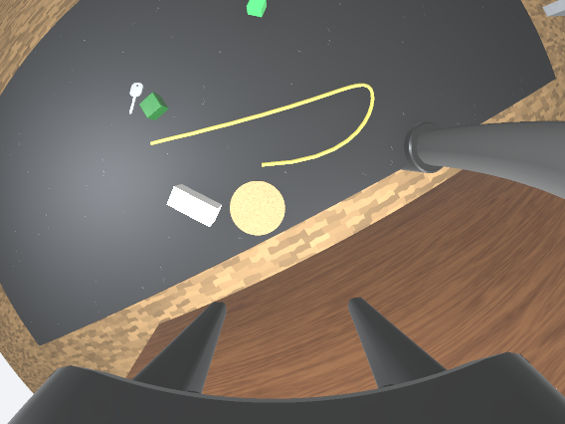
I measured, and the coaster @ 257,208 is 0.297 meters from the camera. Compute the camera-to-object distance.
0.297 meters
